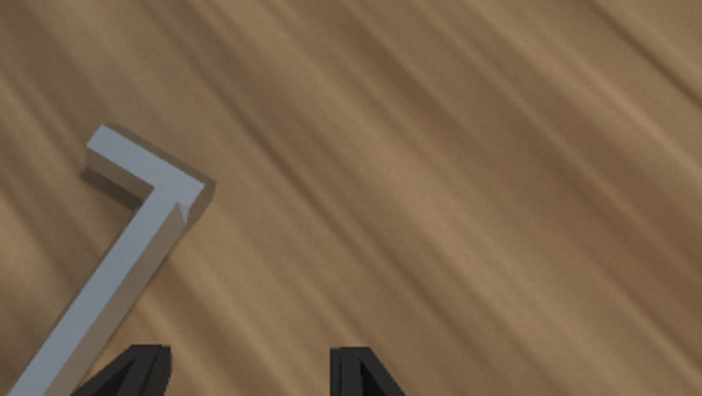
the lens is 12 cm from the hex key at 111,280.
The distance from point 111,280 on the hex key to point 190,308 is 1.4 cm.
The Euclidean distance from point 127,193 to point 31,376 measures 3.3 cm.
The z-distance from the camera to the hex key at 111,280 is 12 cm.
